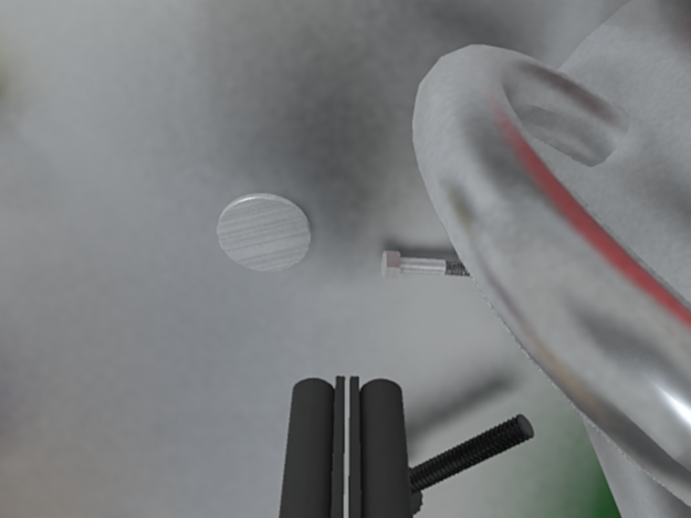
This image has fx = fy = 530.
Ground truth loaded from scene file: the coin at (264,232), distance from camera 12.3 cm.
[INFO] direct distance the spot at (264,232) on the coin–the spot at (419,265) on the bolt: 3.7 cm
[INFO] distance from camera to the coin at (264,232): 12.3 cm
